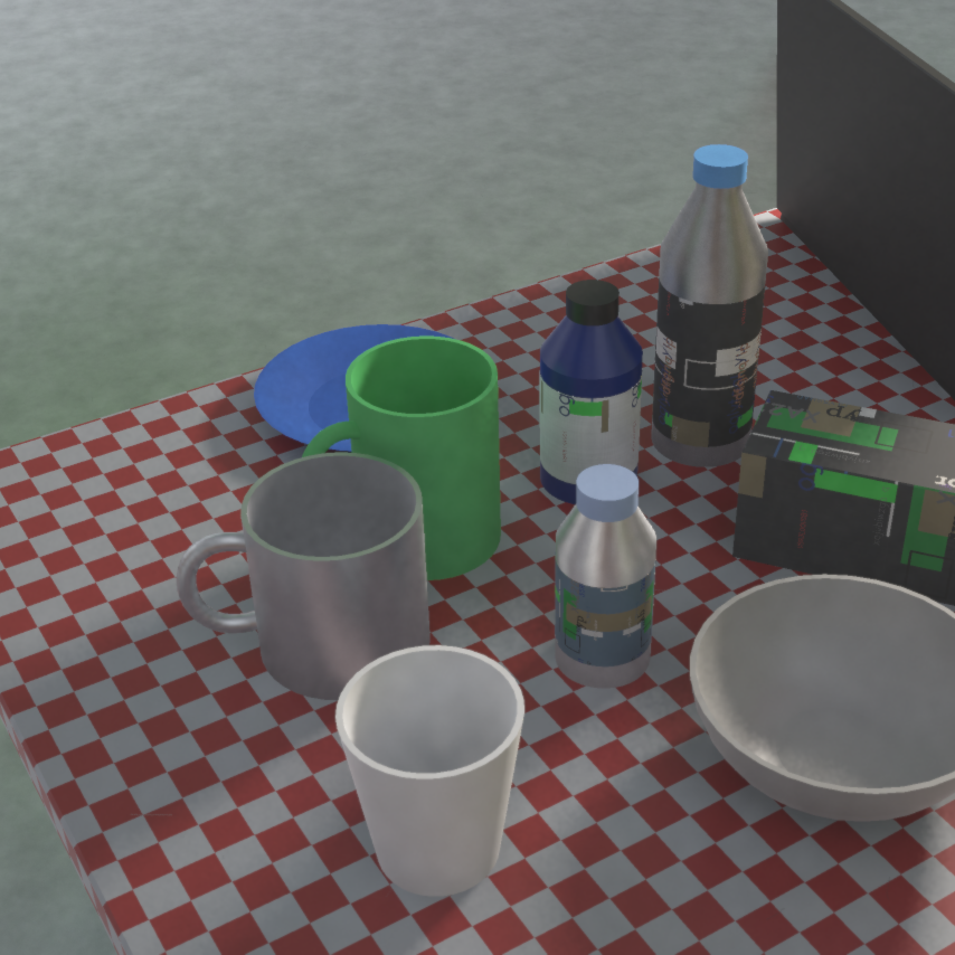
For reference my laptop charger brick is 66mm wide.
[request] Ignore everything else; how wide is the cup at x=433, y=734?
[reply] 71mm
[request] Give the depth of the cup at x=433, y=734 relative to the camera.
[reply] 711mm
